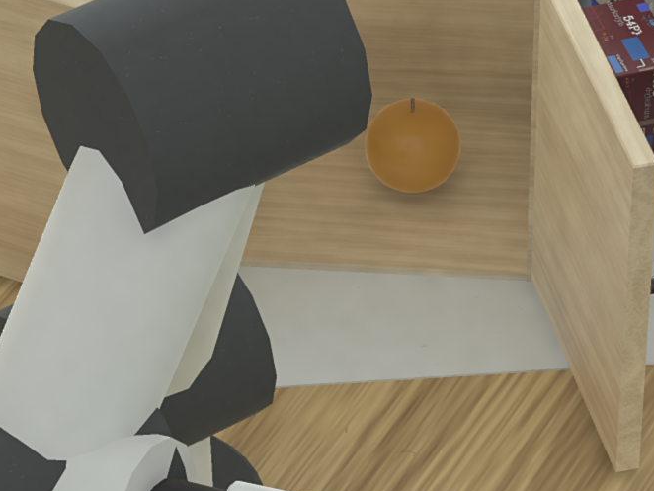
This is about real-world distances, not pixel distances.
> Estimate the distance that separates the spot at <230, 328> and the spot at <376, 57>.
around 0.4 m
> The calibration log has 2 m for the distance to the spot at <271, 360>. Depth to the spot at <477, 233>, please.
around 2.3 m
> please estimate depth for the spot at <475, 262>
around 2.3 m
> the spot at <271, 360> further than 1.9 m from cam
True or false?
true
